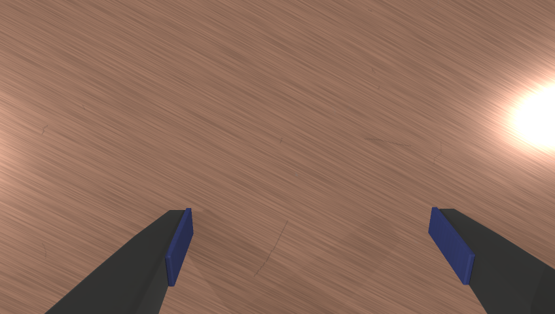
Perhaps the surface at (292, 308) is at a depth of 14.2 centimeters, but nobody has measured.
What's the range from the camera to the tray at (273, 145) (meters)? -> 0.122 m.
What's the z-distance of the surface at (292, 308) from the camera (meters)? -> 0.118 m.
